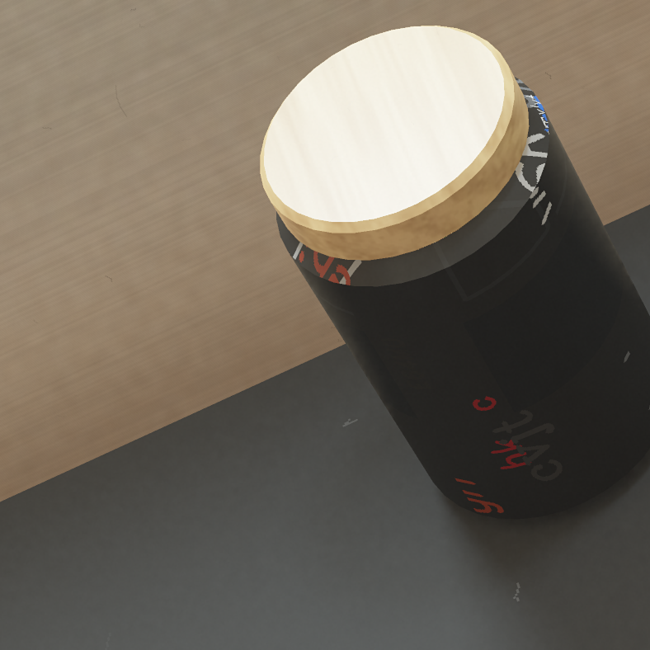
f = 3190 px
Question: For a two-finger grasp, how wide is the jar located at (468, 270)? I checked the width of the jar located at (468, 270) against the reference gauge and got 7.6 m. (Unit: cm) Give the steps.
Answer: 7.6 m can't be right, so I'll go by the picture.
Distance ≈ 85.4 cm
Edge pixels: (342, 338), (594, 208)
Size in the image = √((594 - 342)² + (338 - 208)²) = 284 px
Real size = distance × size in the image / focal length = 85.4 × 284 / 3190 = 7.6 cm
